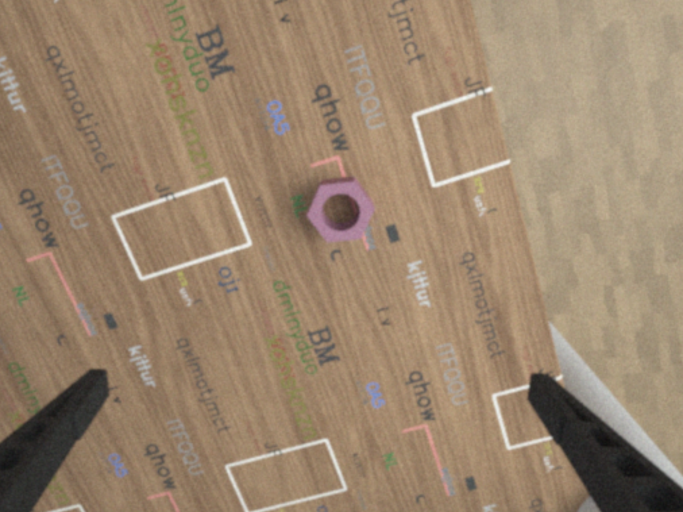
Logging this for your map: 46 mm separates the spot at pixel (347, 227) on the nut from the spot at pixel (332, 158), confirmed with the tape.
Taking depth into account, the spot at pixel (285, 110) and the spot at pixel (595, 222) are 991 mm apart.
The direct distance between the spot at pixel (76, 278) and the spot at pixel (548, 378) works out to 327 mm.
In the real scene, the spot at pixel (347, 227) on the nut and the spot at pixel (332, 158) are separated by 46 mm, point to point.
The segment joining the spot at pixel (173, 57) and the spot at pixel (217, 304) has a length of 168 mm.
